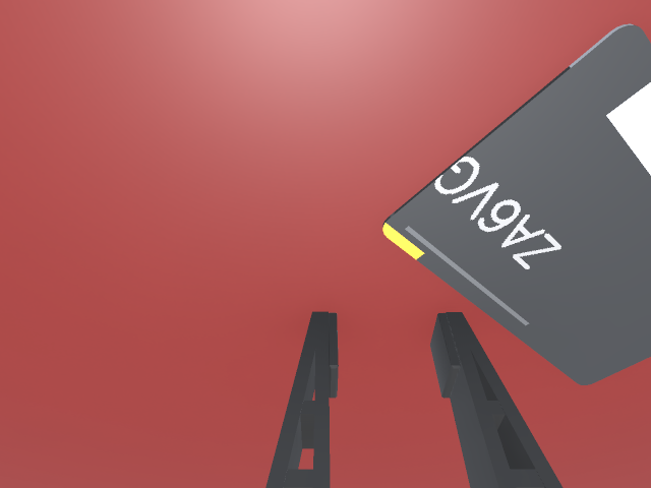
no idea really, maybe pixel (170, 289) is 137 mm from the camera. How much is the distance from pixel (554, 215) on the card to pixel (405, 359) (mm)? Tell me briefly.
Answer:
About 54 mm apart.
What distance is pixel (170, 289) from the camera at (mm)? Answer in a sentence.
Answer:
The depth is 103 mm.
